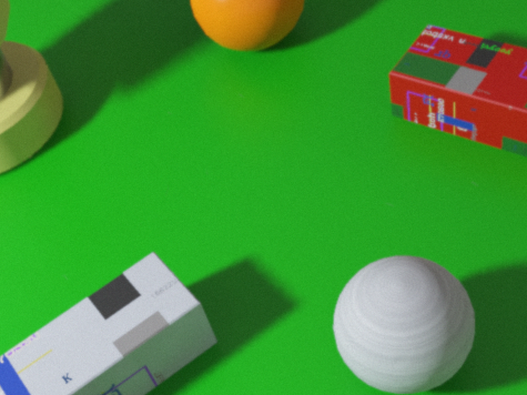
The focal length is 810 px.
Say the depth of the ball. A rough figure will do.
34 cm
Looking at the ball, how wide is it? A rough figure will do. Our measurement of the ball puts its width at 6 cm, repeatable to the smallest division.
6 cm
